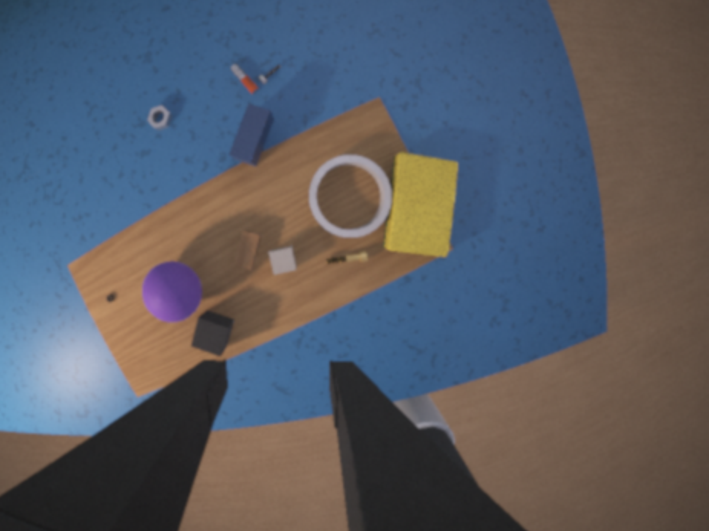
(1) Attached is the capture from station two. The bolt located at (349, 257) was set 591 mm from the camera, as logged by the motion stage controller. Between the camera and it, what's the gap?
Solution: The distance from the camera to the bolt located at (349, 257) is 591 mm.
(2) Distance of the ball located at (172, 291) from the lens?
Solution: The distance from the camera to the ball located at (172, 291) is 490 mm.
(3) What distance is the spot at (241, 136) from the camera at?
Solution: In camera coordinates, the spot at (241, 136) has a depth of 507 mm.
